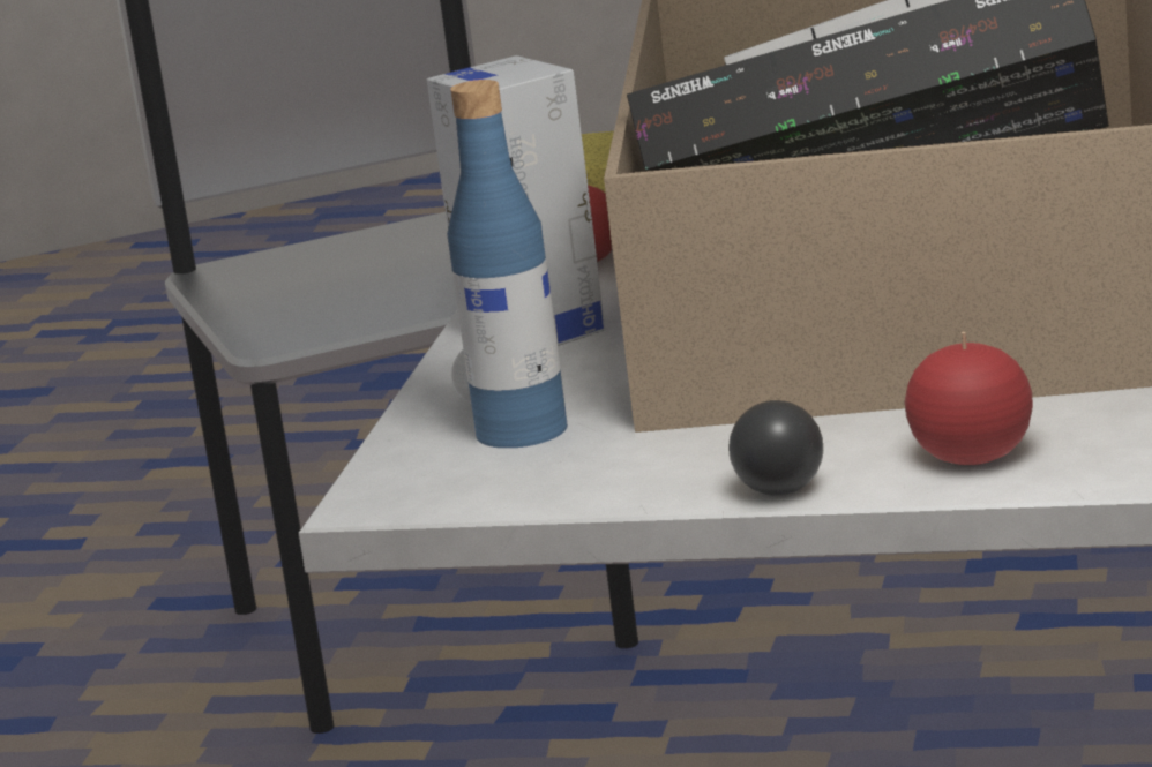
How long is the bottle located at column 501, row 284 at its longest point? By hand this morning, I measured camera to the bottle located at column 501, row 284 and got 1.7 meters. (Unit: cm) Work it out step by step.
Depth = 170.0 cm, as given
Opposite edges: (473, 81), (524, 447)
Span in pixels = sqrt((524 - 473)^2 + (447 - 81)^2) = 370 px
Focal length: about 2680 px
Real span = depth * span in pixels / focal length = 170.0 * 370 / 2680 = 23.5 cm
